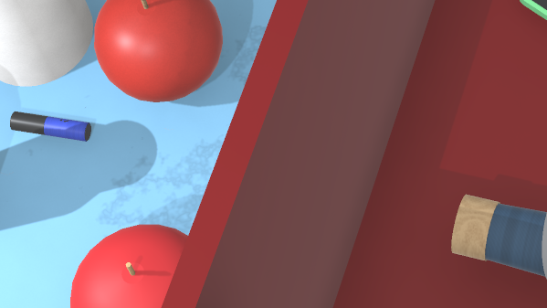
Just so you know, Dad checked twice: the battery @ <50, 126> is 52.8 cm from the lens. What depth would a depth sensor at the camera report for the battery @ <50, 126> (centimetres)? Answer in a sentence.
The distance between the lens and the battery @ <50, 126> is 52.8 centimetres.
